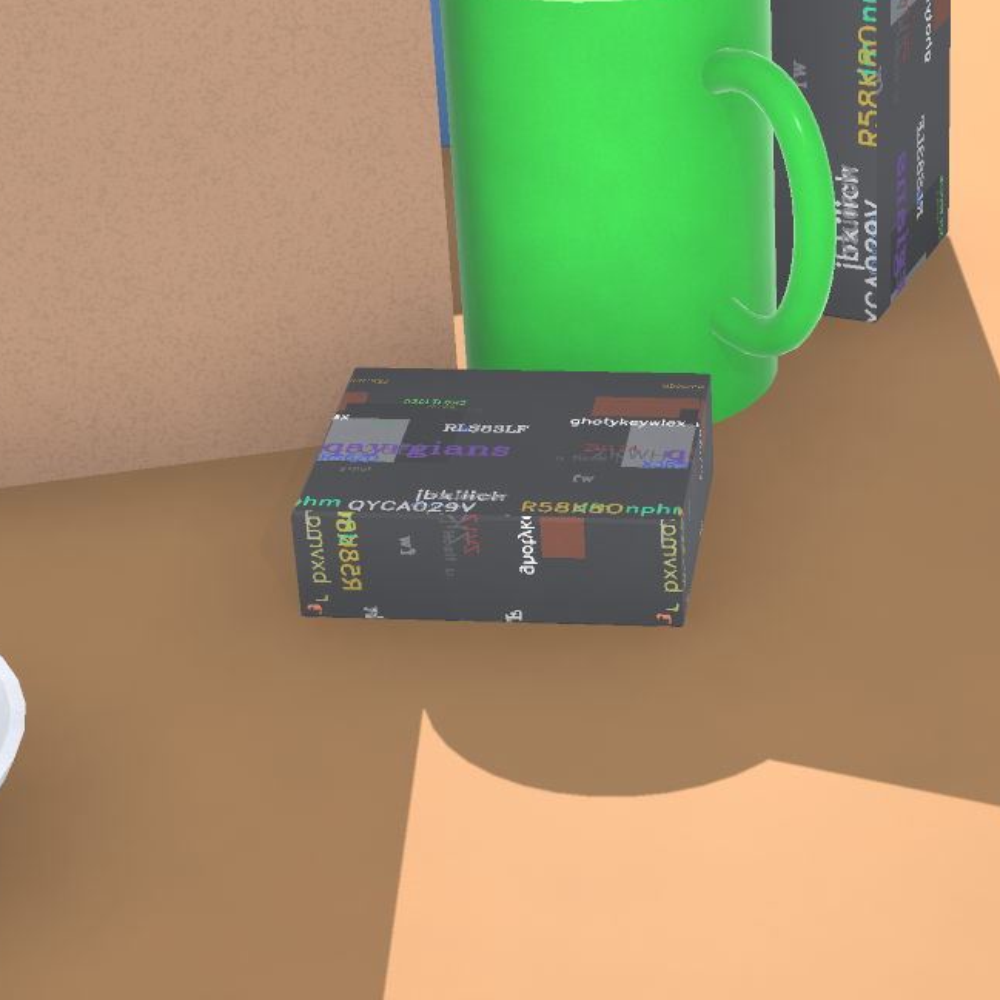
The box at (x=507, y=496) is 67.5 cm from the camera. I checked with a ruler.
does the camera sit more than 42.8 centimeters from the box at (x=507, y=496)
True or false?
true

